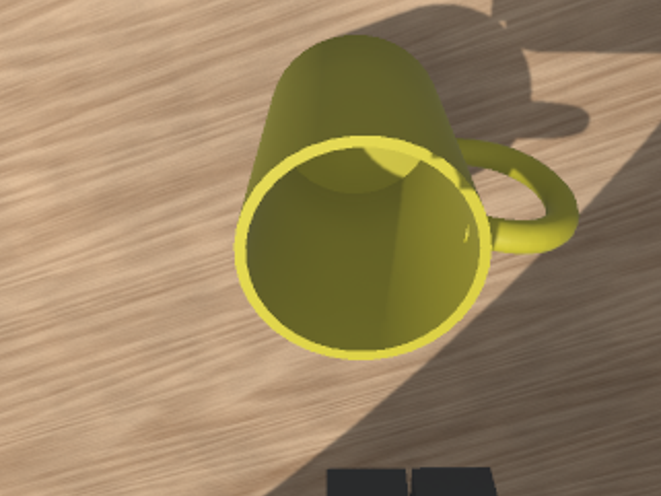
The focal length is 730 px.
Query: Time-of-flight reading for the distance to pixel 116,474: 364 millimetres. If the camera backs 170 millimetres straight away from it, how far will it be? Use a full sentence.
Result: That comes to 534 millimetres.
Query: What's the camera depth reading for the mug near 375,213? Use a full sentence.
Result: Along the camera's viewing axis, the mug near 375,213 is 268 millimetres out.
